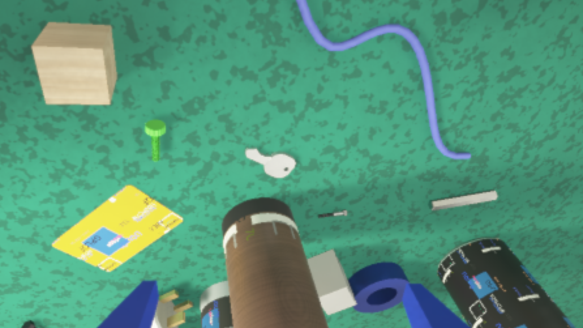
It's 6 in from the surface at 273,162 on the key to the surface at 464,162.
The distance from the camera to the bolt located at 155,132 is 8 in.
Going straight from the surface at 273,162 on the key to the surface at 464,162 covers 6 in.
